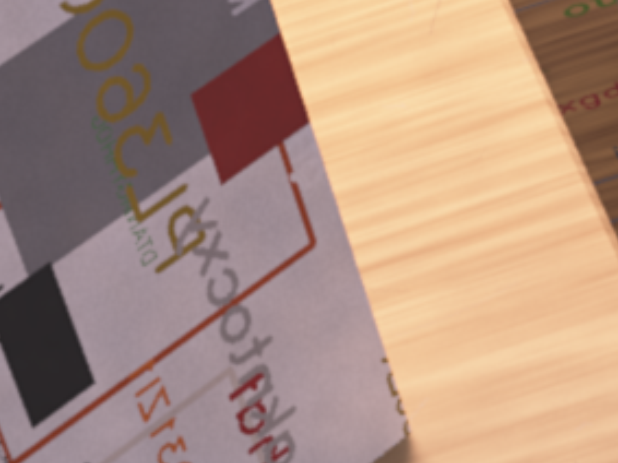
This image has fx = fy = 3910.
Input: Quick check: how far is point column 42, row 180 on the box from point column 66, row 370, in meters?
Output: approximately 0.039 m
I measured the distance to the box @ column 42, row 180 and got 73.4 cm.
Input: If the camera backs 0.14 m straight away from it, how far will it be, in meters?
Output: 0.874 m
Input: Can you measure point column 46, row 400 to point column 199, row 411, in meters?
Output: approximately 0.039 m
